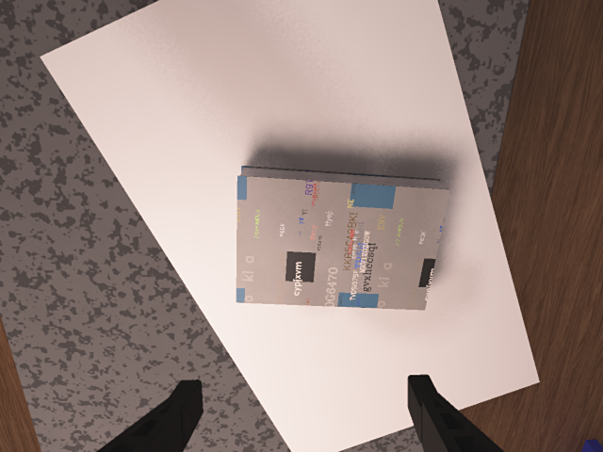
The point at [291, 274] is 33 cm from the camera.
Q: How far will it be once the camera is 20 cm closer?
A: 13 cm
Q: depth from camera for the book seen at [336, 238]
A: Approximately 31.9 cm
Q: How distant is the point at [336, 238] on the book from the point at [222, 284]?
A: Approximately 10.6 cm
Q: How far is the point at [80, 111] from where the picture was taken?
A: Approximately 30.7 cm
